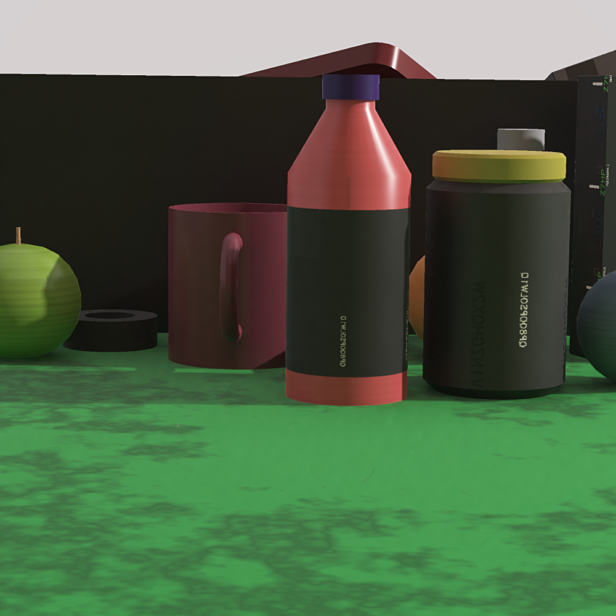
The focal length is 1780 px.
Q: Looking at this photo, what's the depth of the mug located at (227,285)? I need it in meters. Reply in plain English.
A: Estimated at 0.997 m.
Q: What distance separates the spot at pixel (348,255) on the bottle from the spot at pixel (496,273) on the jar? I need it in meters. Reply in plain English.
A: Estimated: 0.081 m.
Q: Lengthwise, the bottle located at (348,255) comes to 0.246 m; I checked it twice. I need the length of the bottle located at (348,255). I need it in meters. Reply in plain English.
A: 0.246 m end to end.
